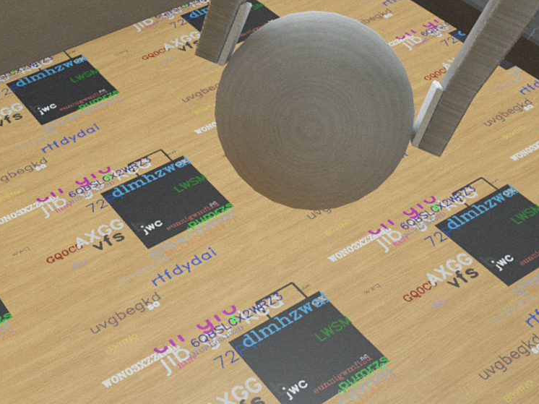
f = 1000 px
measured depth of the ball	30.2 cm
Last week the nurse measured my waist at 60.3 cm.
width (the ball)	6.4 cm
